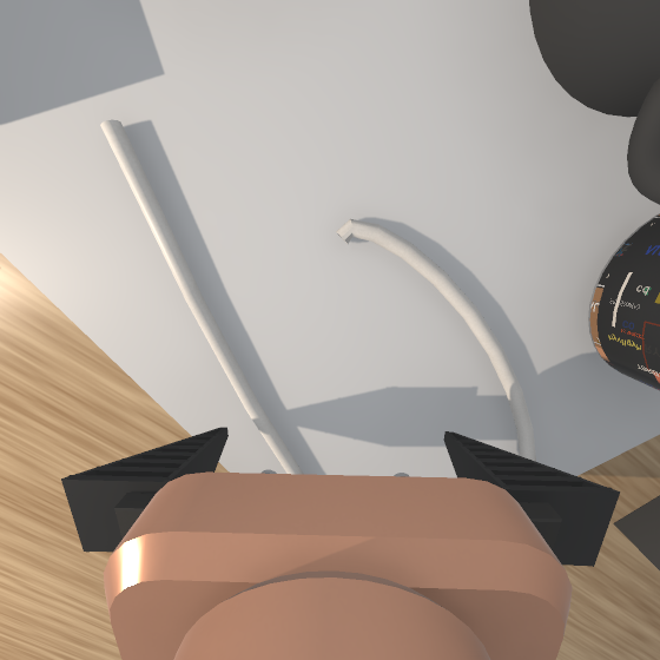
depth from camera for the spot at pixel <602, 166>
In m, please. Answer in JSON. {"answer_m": 0.107}
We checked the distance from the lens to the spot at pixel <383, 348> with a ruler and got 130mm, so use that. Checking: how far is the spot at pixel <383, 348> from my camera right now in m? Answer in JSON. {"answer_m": 0.13}
